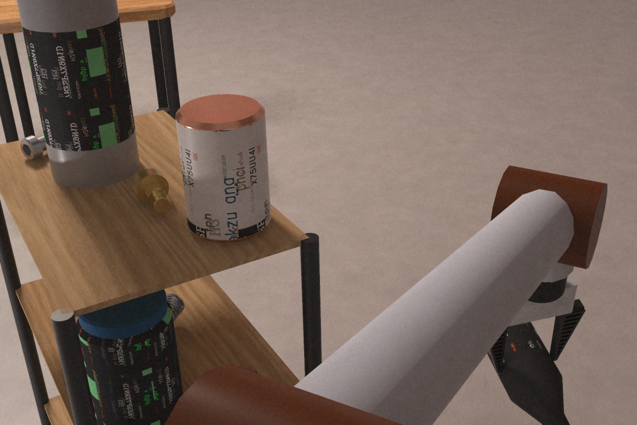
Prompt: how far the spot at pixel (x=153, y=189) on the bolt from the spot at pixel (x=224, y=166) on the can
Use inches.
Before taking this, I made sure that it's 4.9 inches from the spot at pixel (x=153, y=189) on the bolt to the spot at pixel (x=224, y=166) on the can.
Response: 4.9 inches

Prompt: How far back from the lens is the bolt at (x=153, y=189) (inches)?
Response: approximately 31.6 inches

